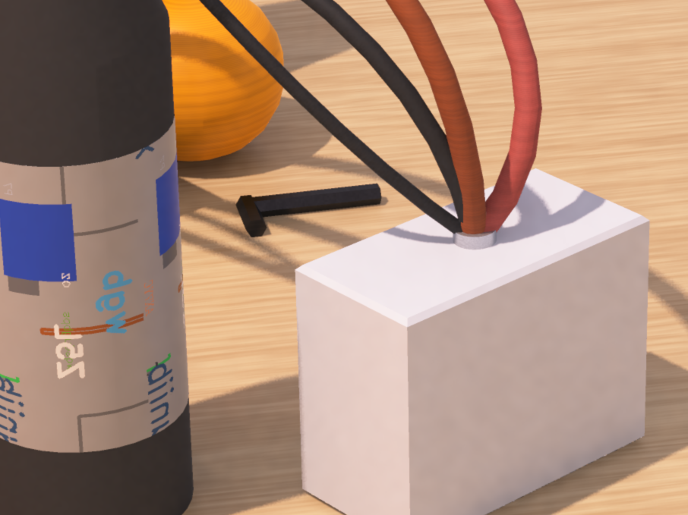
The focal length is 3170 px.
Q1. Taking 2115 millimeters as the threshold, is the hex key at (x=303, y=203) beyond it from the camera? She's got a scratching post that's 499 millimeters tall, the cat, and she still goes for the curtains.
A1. No.

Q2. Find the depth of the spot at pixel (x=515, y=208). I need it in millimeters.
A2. Approx. 1144 millimeters.

